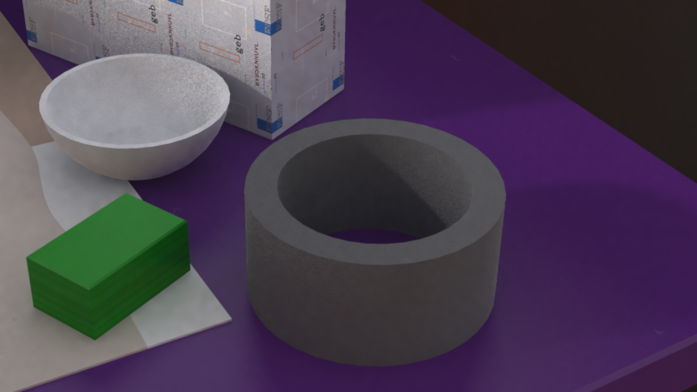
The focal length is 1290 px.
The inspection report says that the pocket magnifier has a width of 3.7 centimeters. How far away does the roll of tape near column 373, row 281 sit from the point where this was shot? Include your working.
True span ≈ 9.7 cm
Endpoints: (246, 242), (500, 242)
Apparent span = 500 − 246 = 254 px
Distance from the camera = focal length × true span ÷ apparent span = 1290 × 9.7 ÷ 254 = 49.3 cm
